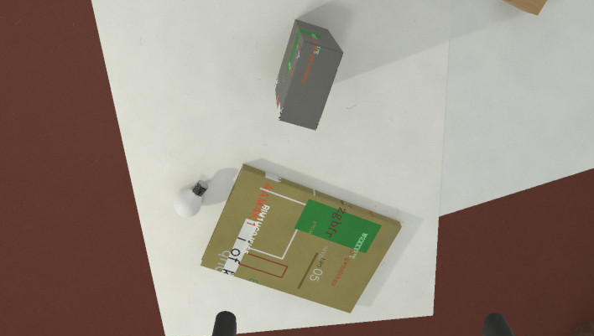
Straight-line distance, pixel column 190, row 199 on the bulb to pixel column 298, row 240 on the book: 12 cm.
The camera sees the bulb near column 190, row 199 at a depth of 50 cm.
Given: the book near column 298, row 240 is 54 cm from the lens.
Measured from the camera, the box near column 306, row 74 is 38 cm away.
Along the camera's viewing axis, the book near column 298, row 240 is 54 cm out.
